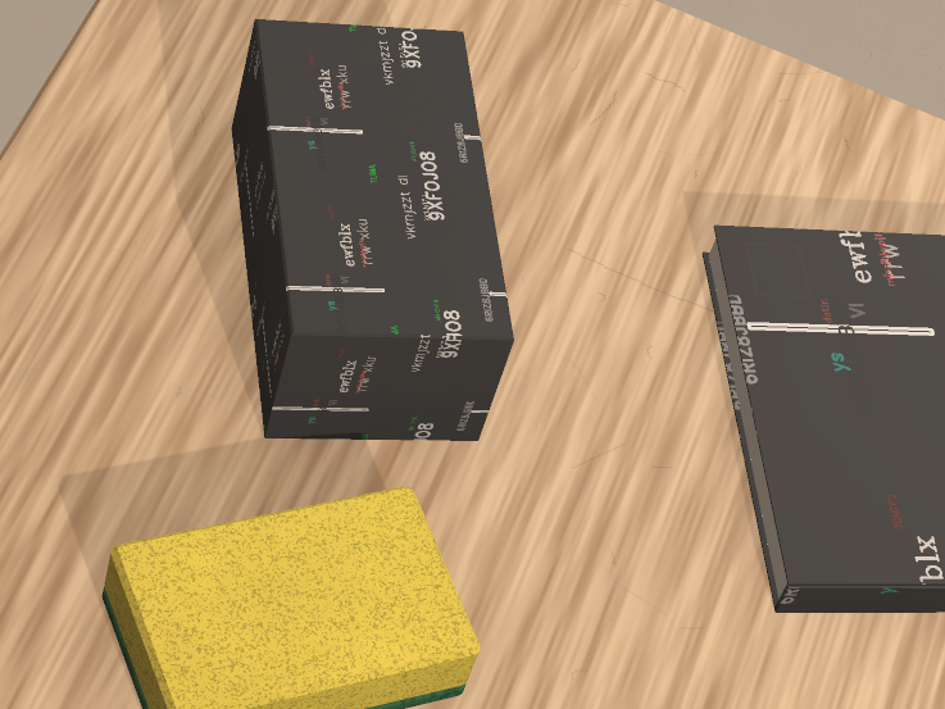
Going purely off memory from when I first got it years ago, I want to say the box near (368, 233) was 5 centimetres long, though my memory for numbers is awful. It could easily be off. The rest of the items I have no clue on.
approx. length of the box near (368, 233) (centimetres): 15
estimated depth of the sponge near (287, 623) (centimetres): 96
